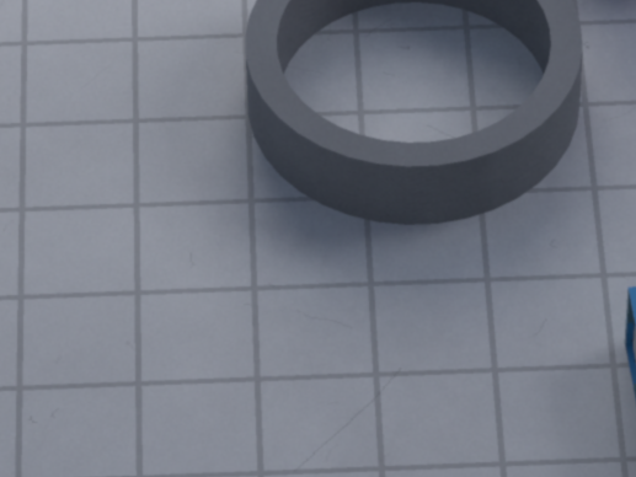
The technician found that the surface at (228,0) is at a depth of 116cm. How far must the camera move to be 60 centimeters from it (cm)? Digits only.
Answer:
56
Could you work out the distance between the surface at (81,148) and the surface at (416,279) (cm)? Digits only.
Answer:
10.1
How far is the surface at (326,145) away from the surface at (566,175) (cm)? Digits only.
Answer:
6.8
